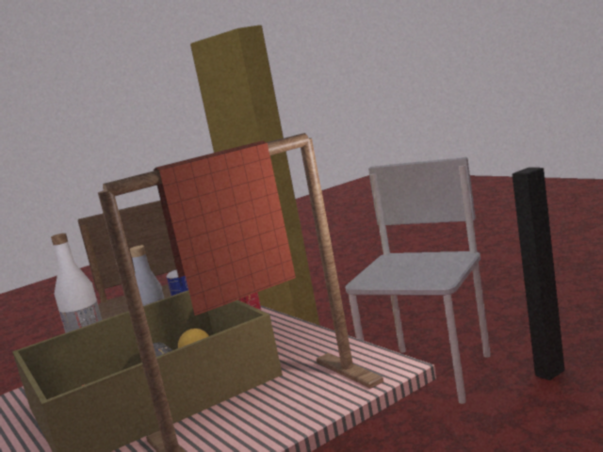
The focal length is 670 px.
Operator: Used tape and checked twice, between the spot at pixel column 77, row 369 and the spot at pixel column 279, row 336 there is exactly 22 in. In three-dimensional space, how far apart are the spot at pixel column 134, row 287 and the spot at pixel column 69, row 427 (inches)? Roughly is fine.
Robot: approx. 14 in
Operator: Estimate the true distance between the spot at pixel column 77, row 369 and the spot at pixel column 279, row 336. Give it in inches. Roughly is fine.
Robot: 22 in
